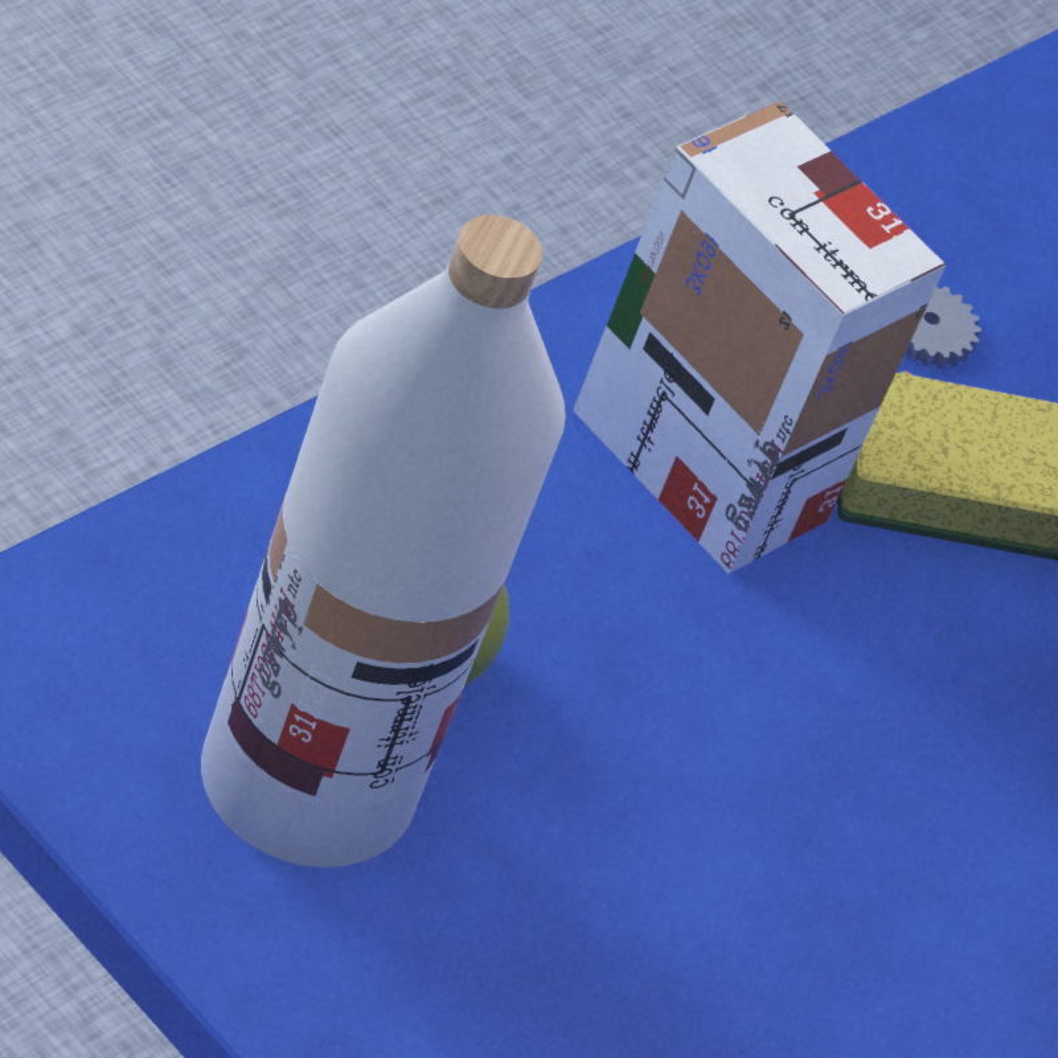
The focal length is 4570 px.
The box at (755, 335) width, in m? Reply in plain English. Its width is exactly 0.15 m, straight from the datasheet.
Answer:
I'll go with the given 0.15 m.
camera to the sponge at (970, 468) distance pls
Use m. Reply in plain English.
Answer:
It's 2.5 m away.
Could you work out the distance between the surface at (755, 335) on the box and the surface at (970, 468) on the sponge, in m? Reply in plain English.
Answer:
Straight line: 0.2 m.
